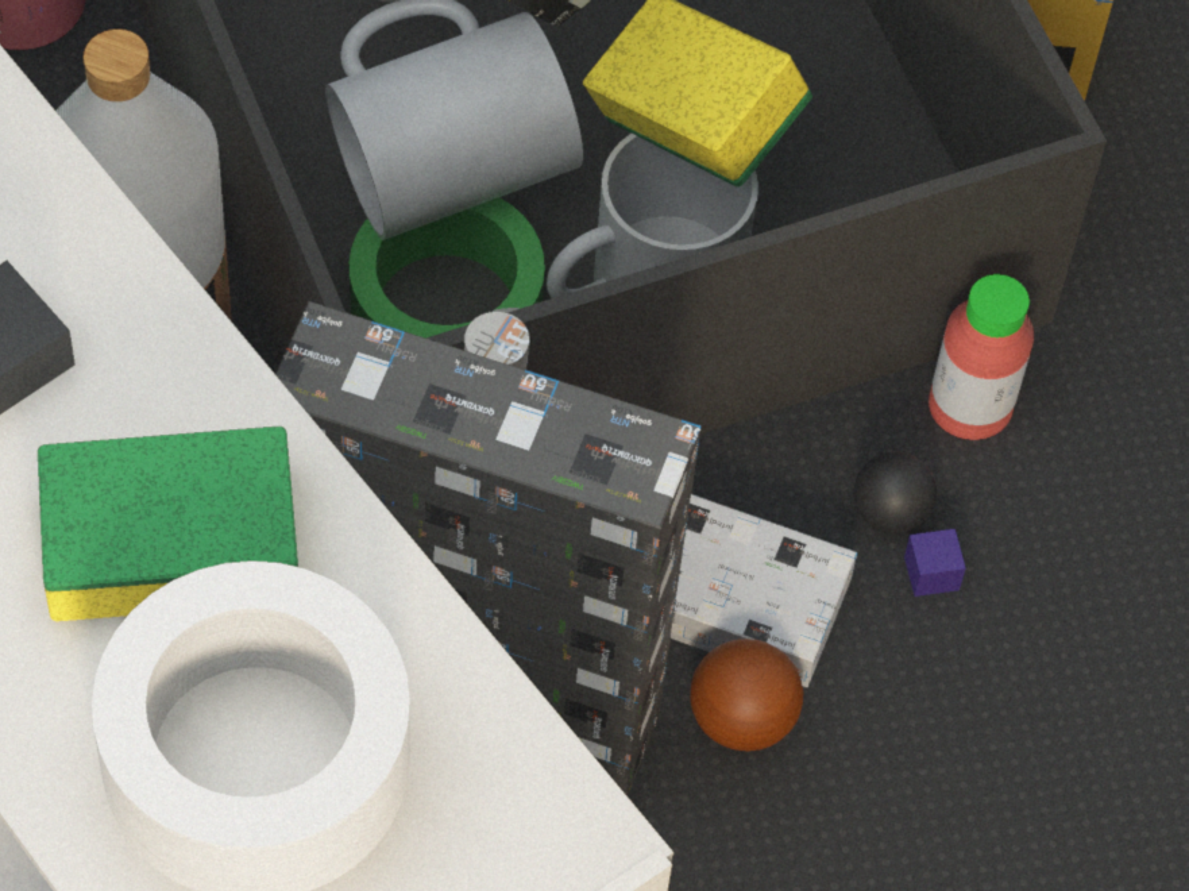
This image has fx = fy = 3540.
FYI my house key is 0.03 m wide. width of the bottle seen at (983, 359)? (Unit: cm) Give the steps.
Distance from the camera ≈ 182.9 cm
Opposite edges: (943, 346), (1025, 367)
Apparent size = √((1025 − 943)² + (367 − 346)²) = 85 px
Physical size = distance from the camera × apparent size / focal length = 182.9 × 85 / 3540 = 4.4 cm
